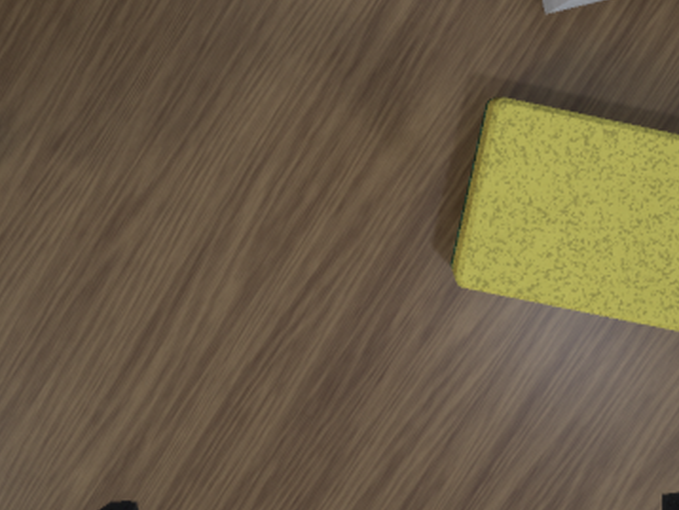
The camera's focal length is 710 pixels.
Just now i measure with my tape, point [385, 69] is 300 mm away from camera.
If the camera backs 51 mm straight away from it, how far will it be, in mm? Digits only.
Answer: 351
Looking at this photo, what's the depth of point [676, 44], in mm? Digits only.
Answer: 288
